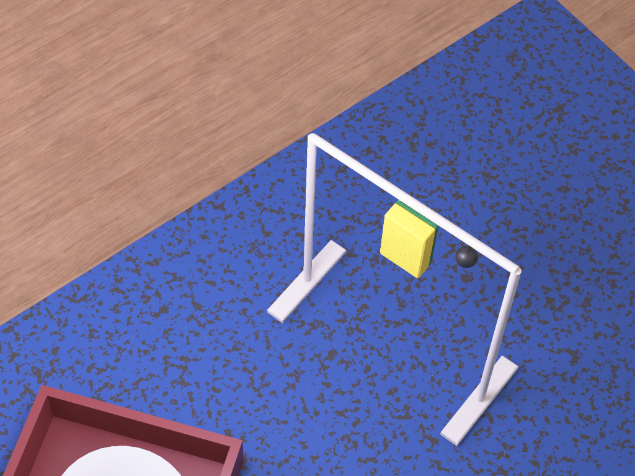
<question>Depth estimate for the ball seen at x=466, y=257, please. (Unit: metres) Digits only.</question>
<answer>1.88</answer>
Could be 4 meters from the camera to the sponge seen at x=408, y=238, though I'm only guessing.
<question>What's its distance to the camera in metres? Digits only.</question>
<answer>1.89</answer>
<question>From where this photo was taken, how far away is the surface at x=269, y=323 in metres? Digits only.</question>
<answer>2.23</answer>
